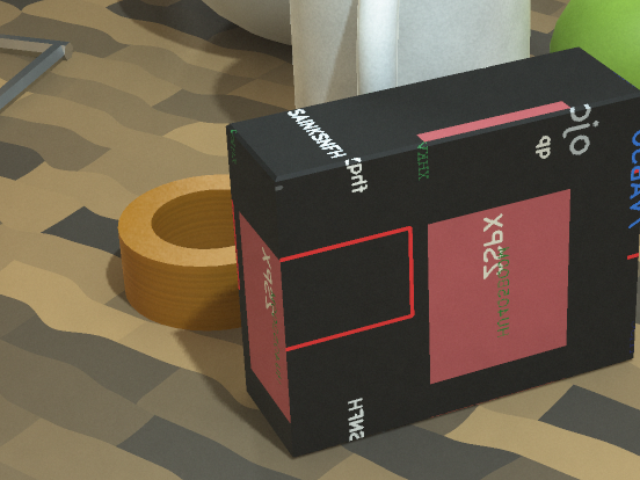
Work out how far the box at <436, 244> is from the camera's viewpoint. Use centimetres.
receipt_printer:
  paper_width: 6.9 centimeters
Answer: about 40 centimeters
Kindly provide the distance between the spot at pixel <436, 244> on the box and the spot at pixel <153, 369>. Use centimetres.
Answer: about 9 centimeters
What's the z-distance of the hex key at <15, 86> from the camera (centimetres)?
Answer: about 58 centimeters
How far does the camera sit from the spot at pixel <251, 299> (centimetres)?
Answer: about 41 centimeters
